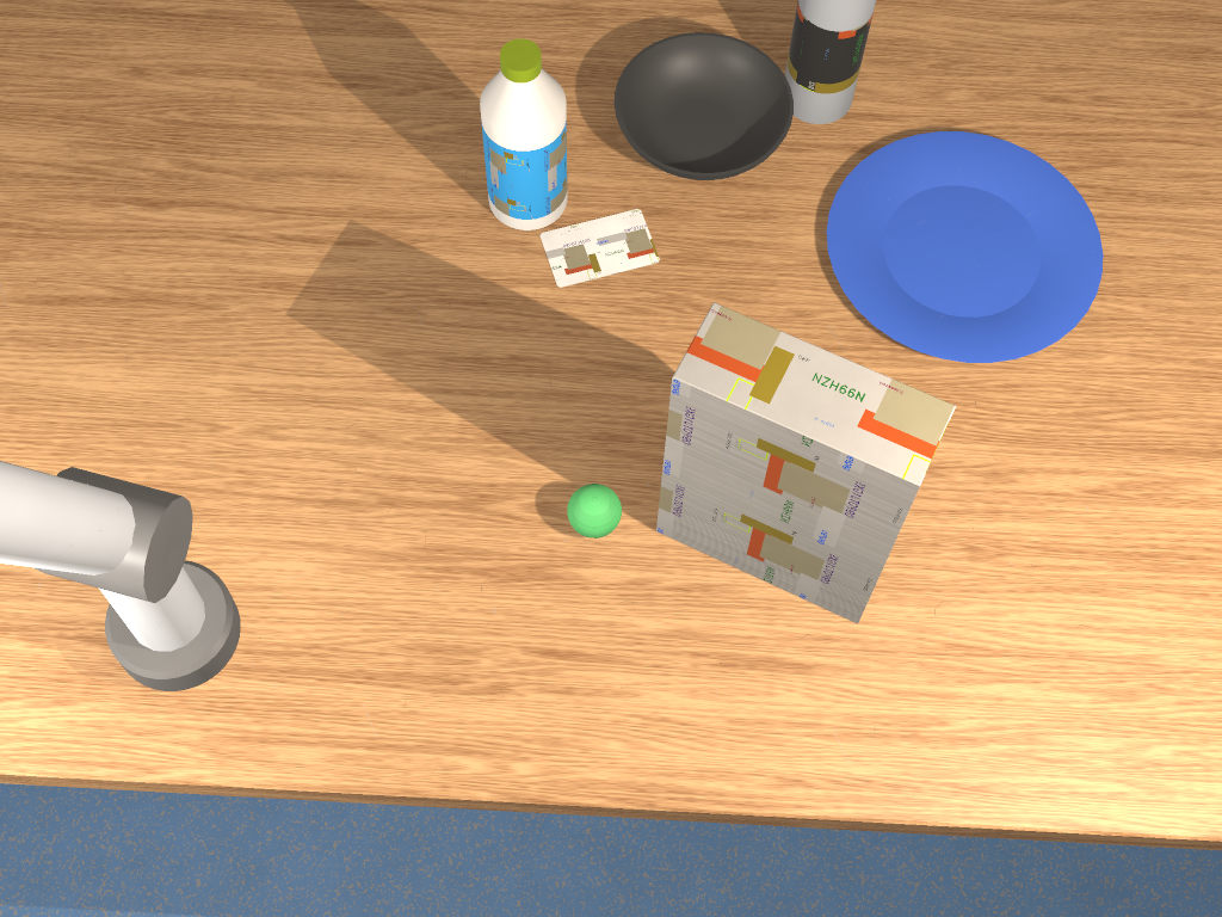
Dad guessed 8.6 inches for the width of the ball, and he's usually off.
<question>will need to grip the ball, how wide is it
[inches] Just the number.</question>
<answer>1.5</answer>
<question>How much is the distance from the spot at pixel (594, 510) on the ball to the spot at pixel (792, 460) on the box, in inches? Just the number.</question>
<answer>8.1</answer>
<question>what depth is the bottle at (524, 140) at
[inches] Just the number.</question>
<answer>46.6</answer>
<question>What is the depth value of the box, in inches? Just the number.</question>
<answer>38.6</answer>
